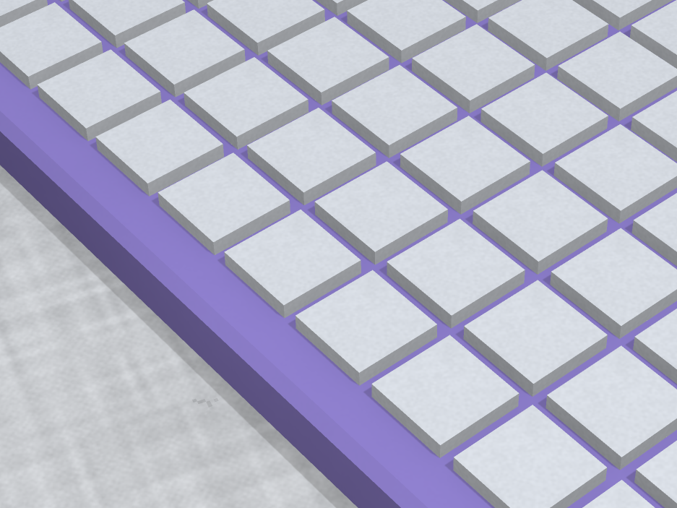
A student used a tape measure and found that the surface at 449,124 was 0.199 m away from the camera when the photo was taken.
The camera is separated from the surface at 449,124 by 0.199 m.
